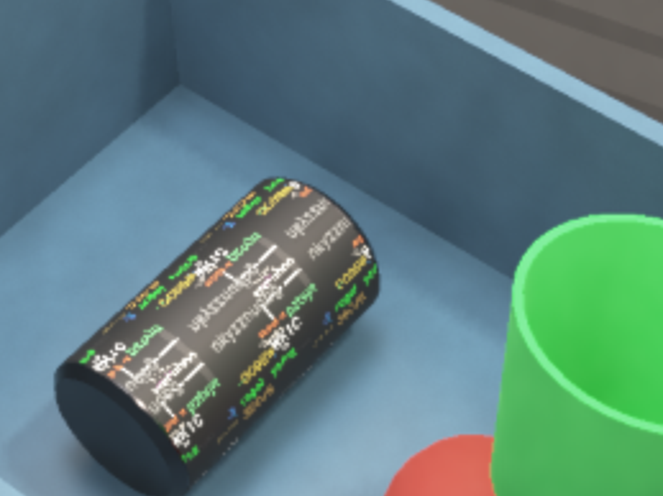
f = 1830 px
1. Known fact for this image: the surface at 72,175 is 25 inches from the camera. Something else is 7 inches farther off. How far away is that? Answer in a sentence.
It works out to 32 inches.
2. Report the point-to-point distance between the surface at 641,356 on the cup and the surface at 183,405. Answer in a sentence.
In the real scene, the surface at 641,356 on the cup and the surface at 183,405 are separated by 5.1 inches, point to point.
